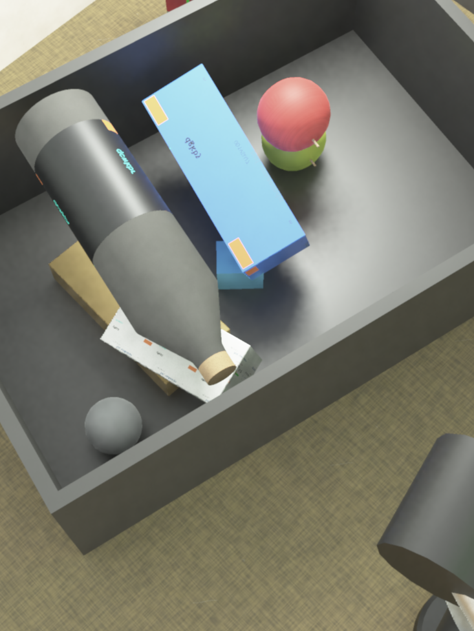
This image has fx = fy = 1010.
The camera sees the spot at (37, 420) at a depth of 40.9 inches.
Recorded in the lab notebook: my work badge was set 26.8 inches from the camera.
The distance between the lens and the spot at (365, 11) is 46.9 inches.
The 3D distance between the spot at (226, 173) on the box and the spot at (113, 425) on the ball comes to 10.8 inches.
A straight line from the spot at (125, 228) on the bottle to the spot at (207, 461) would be 9.2 inches long.
